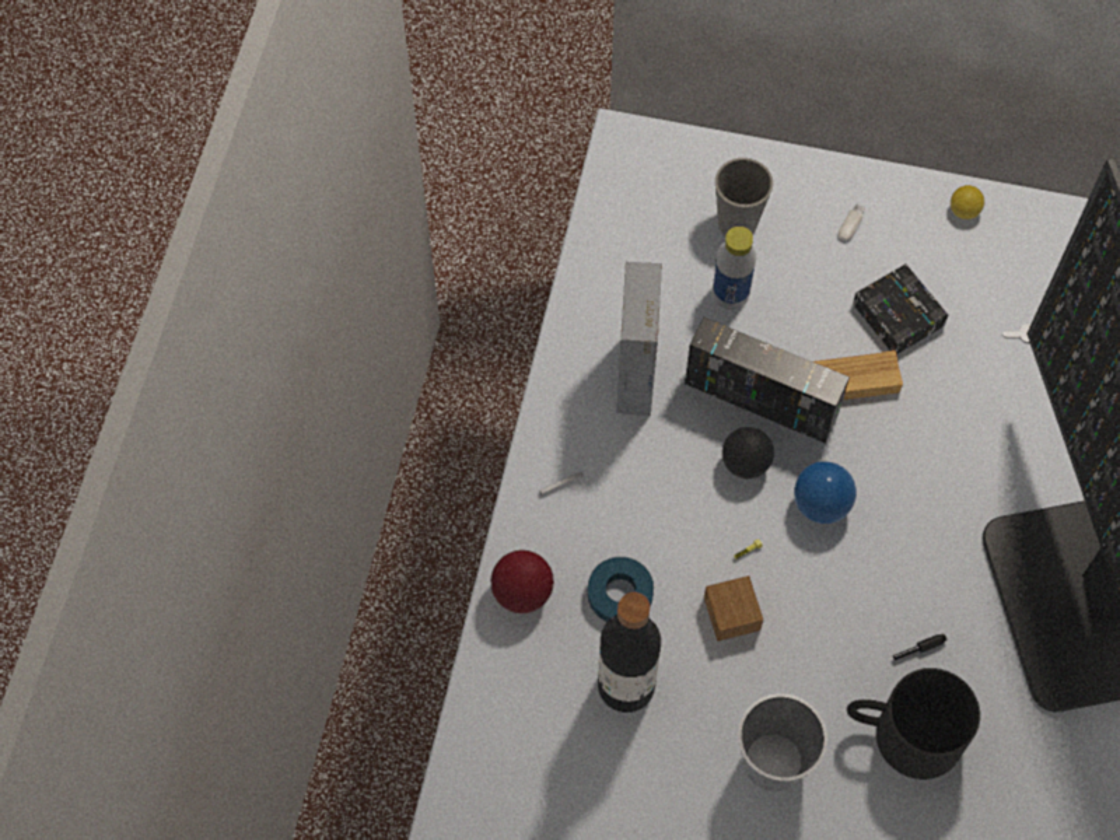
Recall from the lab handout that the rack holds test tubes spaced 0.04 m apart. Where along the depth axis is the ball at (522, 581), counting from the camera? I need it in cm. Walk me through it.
Actual size ~ 6.3 cm
Edges: (500, 603), (543, 560)
Apparent size = sqrt((543 - 500)**2 + (603 - 560)**2) = 61 px
Focal length ~ 1900 px
Distance = focal length * actual size / apparent size = 1900 * 6.3 / 61 = 196.2 cm
